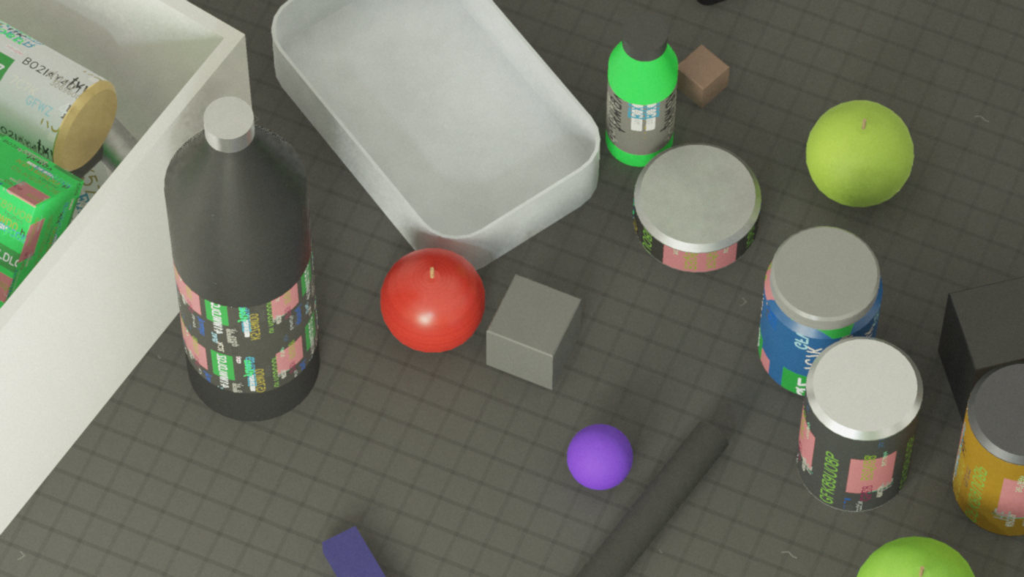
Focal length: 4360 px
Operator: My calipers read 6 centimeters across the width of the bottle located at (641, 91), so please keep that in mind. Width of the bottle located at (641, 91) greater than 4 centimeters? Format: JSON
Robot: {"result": true}
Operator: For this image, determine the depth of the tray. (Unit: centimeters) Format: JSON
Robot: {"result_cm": 396}
